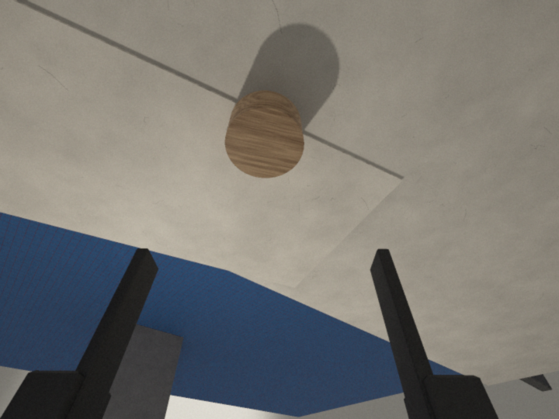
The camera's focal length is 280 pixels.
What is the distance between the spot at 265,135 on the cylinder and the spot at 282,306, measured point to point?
2.188 m.
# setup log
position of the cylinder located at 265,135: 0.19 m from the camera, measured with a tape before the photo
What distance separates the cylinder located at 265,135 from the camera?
0.19 m.
